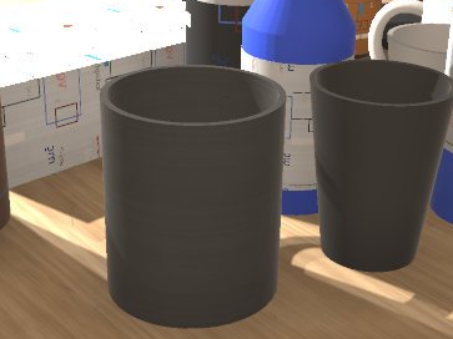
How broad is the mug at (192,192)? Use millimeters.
Somewhere near 76 millimetres.
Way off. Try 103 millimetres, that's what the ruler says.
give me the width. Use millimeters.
I'll go with the given 103 millimetres.
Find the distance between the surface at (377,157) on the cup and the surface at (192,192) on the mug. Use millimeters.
Straight line: 124 millimetres.
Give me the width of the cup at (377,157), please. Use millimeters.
78 millimetres wide.
